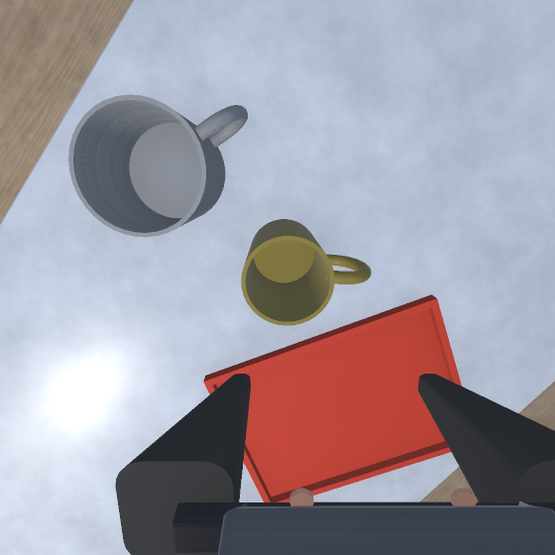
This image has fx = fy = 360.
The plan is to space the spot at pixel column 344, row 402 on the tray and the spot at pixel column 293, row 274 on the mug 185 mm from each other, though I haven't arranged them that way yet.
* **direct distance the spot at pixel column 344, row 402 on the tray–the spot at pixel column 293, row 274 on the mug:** 157 mm
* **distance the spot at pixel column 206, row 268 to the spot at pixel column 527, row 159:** 316 mm
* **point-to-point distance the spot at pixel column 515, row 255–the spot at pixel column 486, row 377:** 135 mm
